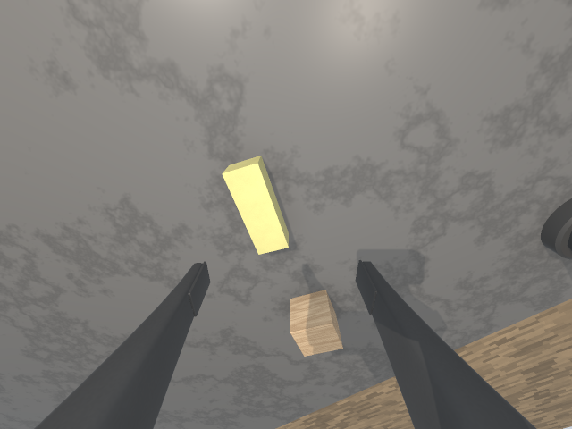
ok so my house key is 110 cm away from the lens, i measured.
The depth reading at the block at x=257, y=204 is 22 cm.
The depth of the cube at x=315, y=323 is 28 cm.
